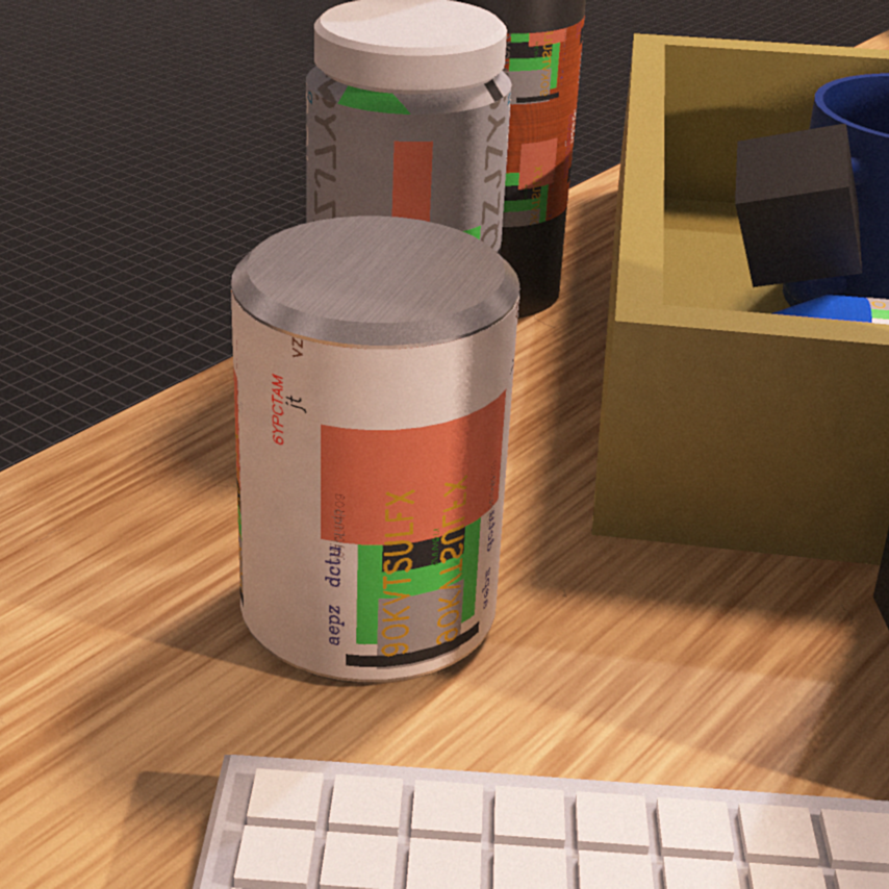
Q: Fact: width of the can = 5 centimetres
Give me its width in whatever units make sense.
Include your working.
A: Real size ≈ 5.0 cm (your figure)
There's nothing to calculate: the width is 5.0 cm.
